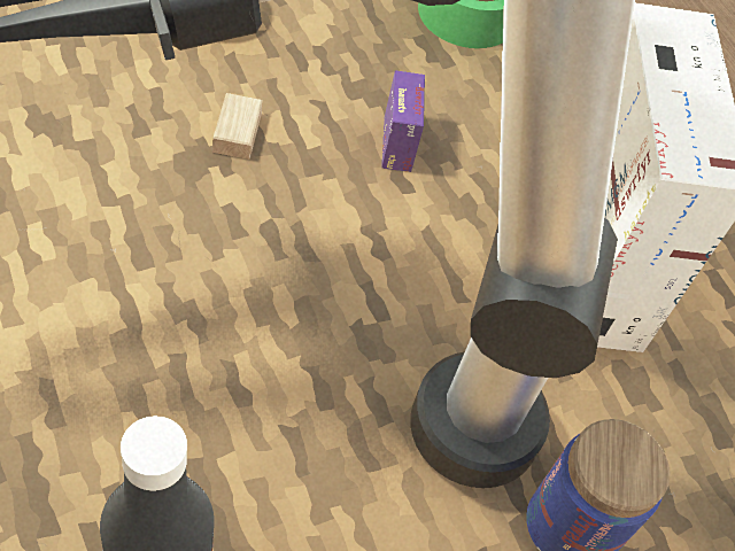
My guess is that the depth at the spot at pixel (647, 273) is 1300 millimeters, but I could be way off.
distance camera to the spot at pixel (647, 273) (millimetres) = 750
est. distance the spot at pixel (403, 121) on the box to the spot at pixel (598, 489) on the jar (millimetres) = 361
